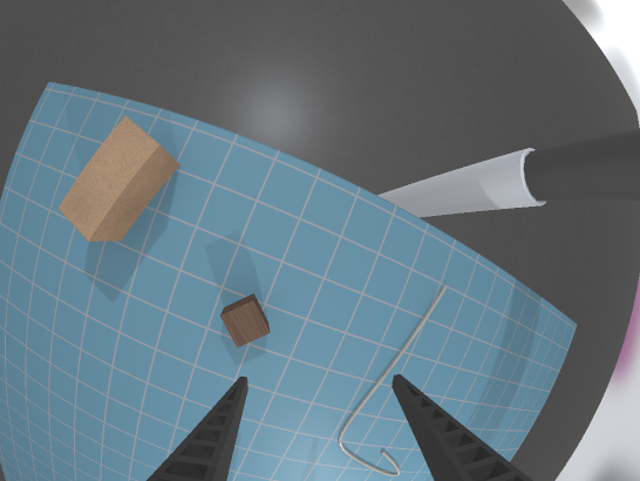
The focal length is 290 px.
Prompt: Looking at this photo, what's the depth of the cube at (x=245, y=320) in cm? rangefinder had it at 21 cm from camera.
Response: The stated value is 21 cm.

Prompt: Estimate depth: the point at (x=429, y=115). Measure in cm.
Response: That's 108.4 cm.

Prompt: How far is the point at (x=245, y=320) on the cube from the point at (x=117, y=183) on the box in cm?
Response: I get 14.1 cm.

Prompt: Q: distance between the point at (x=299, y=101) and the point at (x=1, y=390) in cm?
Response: 111.4 cm

